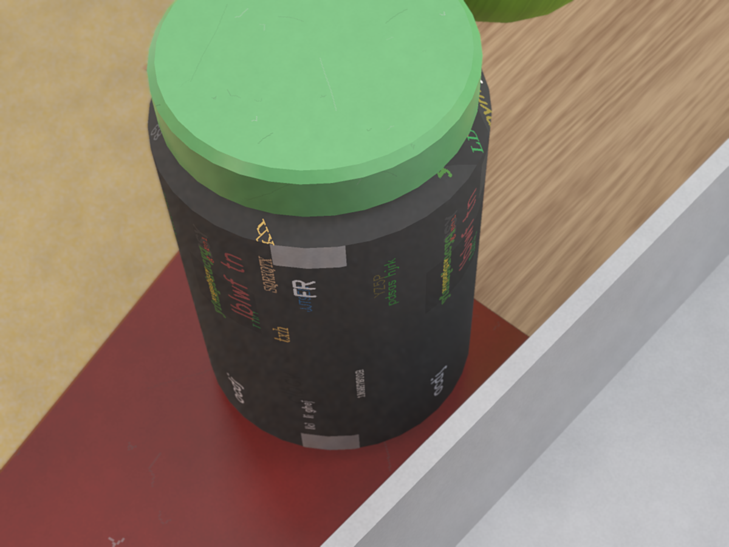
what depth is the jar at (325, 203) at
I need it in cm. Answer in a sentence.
The jar at (325, 203) sits 23.9 cm from the camera.
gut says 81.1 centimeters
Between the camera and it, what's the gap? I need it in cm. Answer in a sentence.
The camera depth at the jar at (325, 203) is 23.9 cm.
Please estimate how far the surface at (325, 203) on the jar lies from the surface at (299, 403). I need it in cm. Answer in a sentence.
In the real scene, the surface at (325, 203) on the jar and the surface at (299, 403) are separated by 8.6 cm, point to point.
